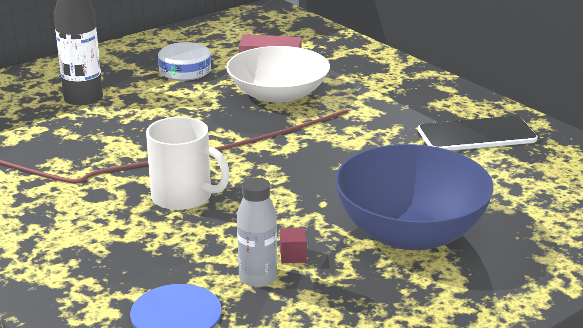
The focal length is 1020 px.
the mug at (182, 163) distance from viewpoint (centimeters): 126
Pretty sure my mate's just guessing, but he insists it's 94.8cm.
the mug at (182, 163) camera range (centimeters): 126
